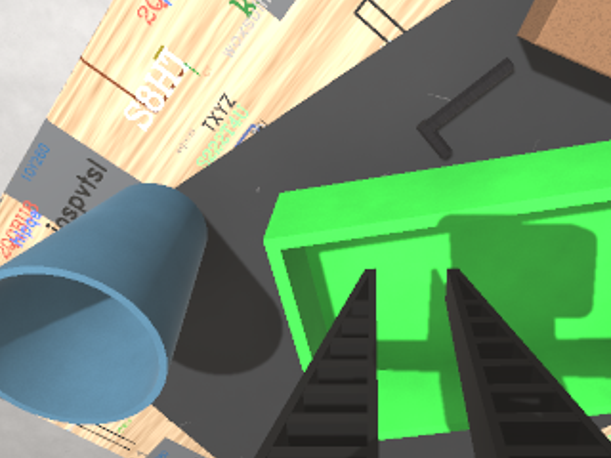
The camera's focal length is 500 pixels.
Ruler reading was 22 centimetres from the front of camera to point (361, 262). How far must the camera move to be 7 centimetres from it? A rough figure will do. 15 centimetres.
